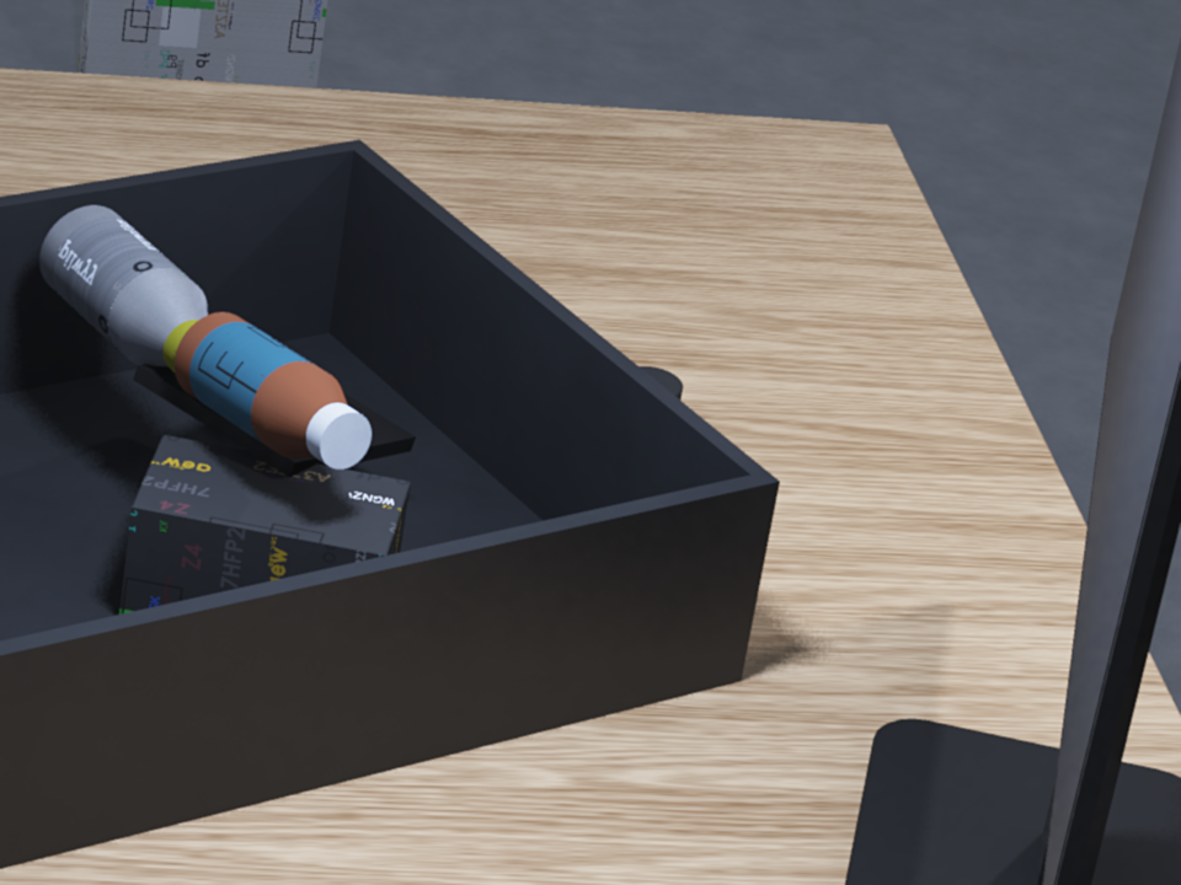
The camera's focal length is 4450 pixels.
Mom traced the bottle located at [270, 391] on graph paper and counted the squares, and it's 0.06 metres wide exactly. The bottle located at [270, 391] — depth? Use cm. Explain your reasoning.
Real size ~ 6.0 cm (given)
Endpoints: (249, 433), (299, 355)
Size in the image = sqrt((299 - 249)**2 + (433 - 355)**2) = 93 px
Depth = focal length * real size / size in the image = 4450 * 6.0 / 93 = 287.1 cm
